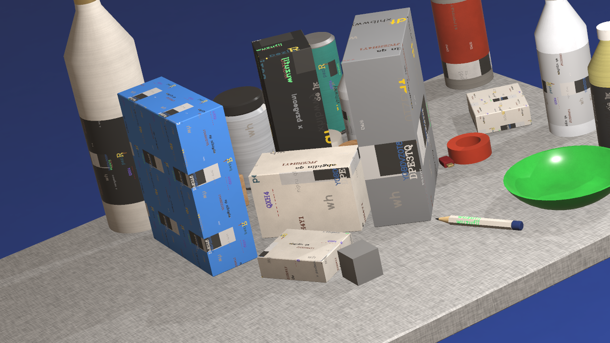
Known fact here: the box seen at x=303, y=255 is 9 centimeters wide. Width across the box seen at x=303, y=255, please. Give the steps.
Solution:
Physical span ≈ 9.0 cm (from the question)
So the width is 9.0 cm.
